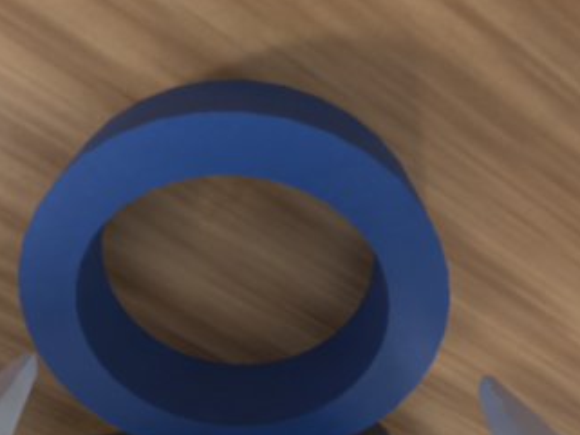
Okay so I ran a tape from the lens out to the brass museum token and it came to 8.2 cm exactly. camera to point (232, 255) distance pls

Approximately 15.7 cm.

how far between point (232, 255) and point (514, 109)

Around 8 cm.

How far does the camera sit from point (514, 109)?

Depth: 13.9 cm.

